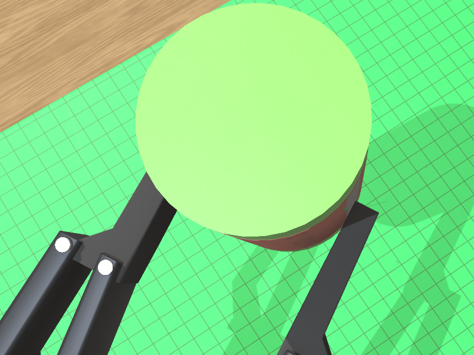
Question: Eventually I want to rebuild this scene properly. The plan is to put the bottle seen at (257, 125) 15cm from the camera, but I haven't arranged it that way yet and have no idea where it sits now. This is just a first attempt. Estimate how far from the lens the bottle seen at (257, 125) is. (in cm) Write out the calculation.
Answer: Real size ≈ 5.3 cm
Endpoints: (142, 83), (366, 157)
Apparent size = √((366 − 142)² + (157 − 83)²) = 236 px
Focal length ≈ 690 px
Depth = focal length × real size ÷ apparent size = 690 × 5.3 ÷ 236 = 15.5 cm
